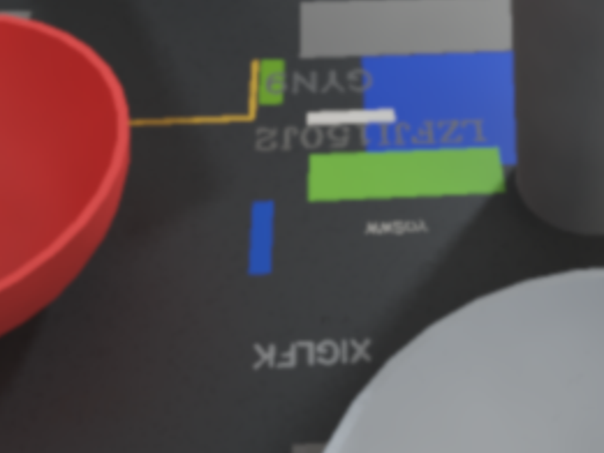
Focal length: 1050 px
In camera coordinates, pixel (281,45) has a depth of 43 centimetres.
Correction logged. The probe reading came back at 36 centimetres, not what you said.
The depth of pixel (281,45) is 36 centimetres.
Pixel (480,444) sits 24 centimetres from the camera.
